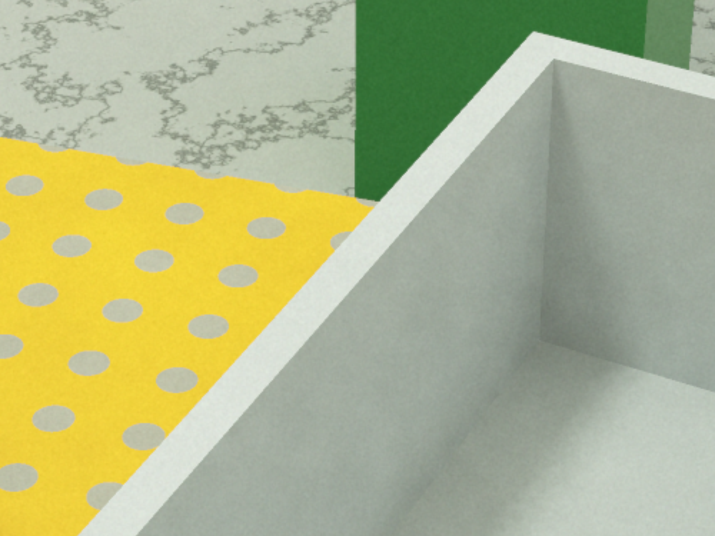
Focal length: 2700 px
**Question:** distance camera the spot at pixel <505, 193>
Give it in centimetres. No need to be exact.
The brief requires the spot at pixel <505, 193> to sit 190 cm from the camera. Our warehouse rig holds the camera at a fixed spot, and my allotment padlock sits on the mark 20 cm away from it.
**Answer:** about 89 cm

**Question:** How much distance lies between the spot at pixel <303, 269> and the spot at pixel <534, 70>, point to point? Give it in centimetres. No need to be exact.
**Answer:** about 15 cm

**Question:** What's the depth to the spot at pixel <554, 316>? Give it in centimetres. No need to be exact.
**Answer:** about 96 cm

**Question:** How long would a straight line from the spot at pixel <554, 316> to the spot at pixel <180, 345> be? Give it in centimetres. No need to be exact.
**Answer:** about 13 cm

